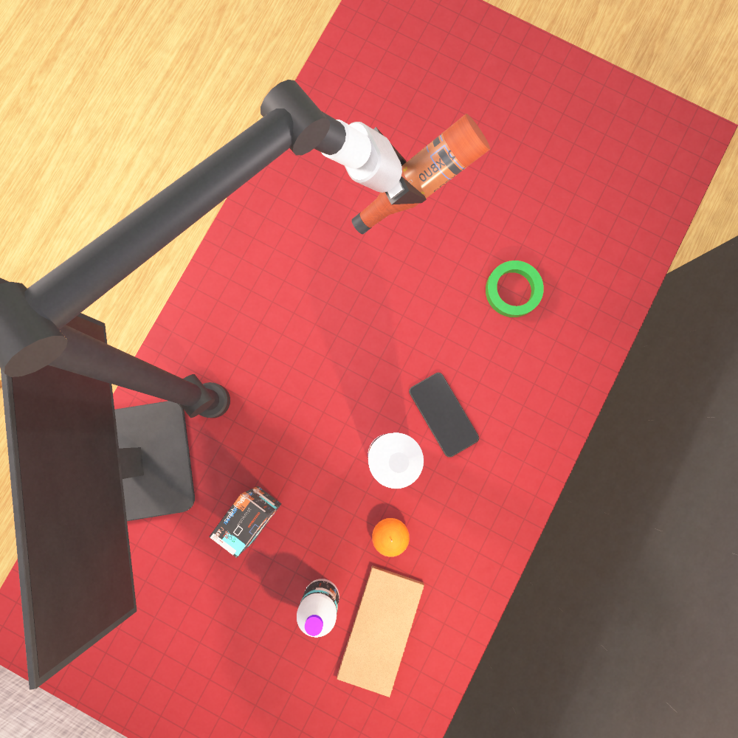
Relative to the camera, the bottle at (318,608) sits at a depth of 100 centimeters.
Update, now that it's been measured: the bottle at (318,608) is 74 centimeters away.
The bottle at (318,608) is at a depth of 74 centimeters.
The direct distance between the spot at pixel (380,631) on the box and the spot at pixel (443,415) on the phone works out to 32 centimeters.
